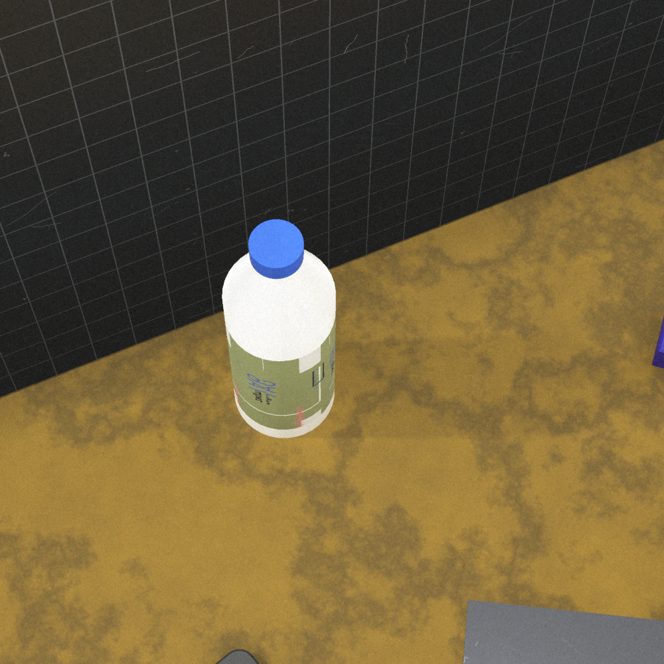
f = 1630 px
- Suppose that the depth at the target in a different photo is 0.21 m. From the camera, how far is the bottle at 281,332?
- 0.92 m.
